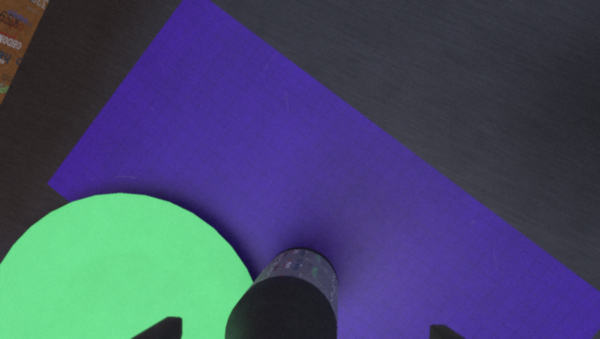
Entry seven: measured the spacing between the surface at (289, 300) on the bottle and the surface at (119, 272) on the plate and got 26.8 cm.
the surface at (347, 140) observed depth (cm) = 48.3
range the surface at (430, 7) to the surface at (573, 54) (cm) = 14.9
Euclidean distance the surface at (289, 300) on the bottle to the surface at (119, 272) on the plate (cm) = 26.8
